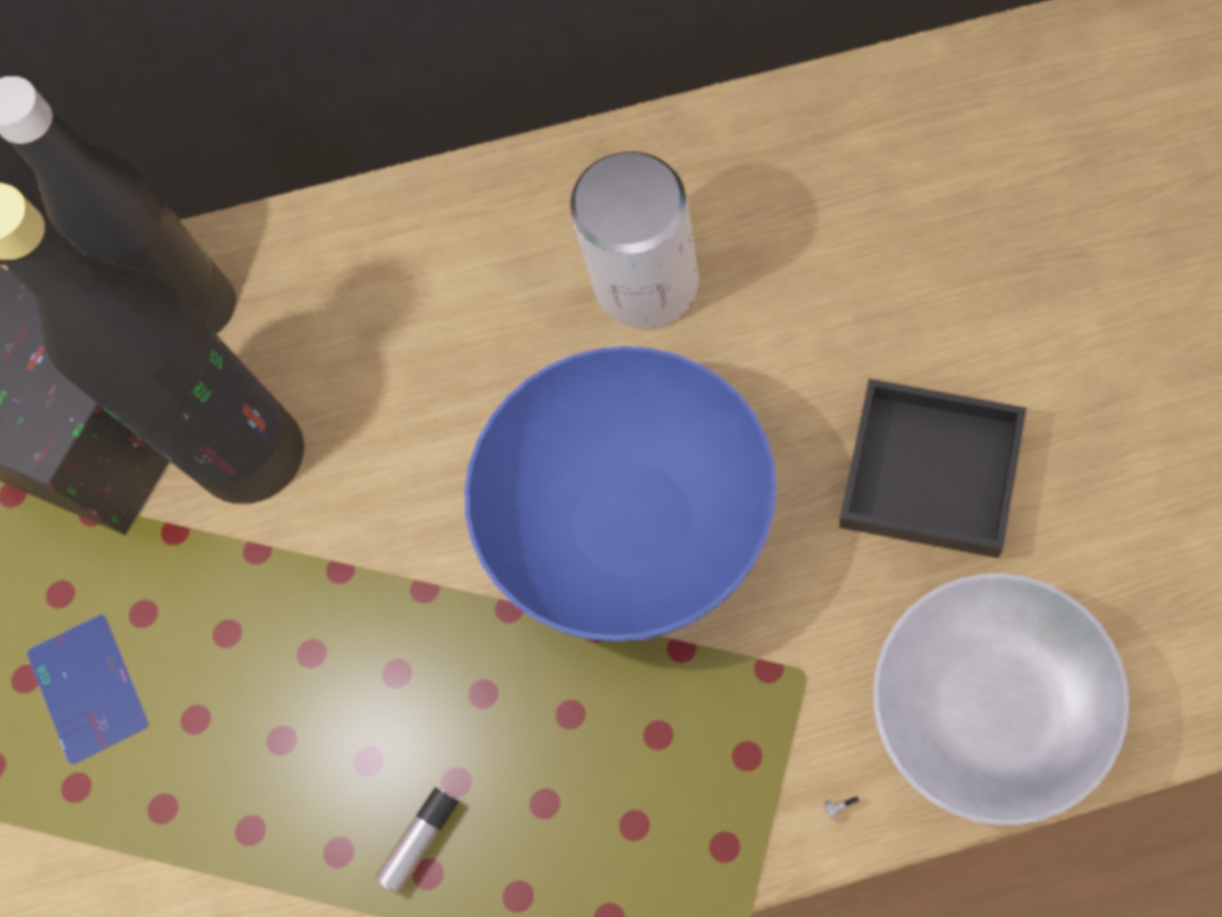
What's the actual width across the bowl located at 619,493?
about 196 millimeters
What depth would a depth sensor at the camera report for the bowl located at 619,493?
about 898 millimeters
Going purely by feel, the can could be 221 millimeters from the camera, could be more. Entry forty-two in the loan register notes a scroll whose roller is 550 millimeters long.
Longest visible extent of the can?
about 121 millimeters
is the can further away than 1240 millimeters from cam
no
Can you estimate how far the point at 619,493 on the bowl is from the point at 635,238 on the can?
about 169 millimeters
